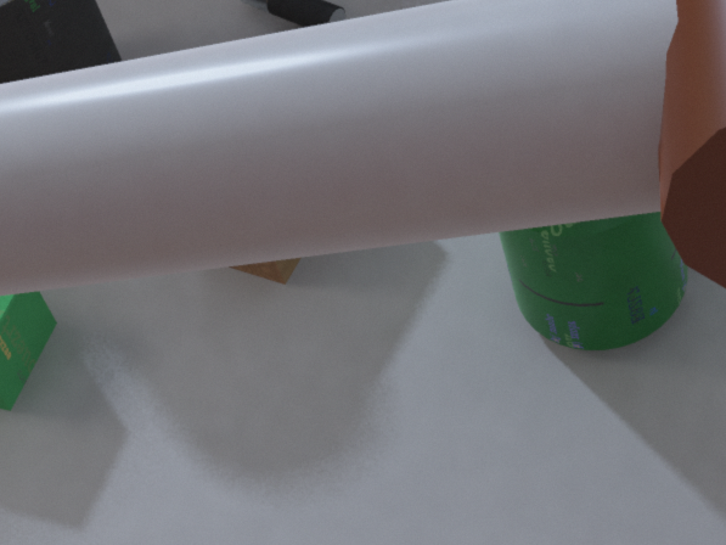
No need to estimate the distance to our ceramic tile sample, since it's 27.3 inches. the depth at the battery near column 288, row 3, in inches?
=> About 38.7 inches
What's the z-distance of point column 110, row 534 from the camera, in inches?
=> About 33.7 inches
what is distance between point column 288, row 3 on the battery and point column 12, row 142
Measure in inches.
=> About 17.4 inches
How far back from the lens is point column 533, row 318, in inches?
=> About 33.6 inches
